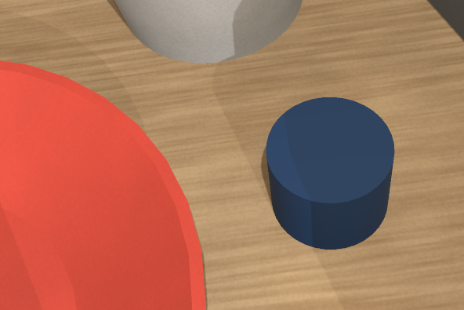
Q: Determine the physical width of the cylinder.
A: 0.028 m.
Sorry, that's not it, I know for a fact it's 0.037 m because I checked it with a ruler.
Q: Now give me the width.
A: 0.037 m.
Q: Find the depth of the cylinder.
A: 0.238 m.
